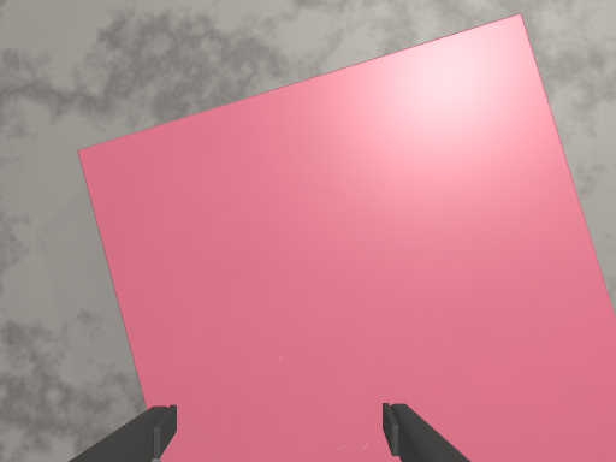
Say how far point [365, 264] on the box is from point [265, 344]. The distance is about 5.6 centimeters.
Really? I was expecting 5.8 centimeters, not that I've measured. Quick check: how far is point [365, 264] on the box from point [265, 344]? ~5.6 centimeters
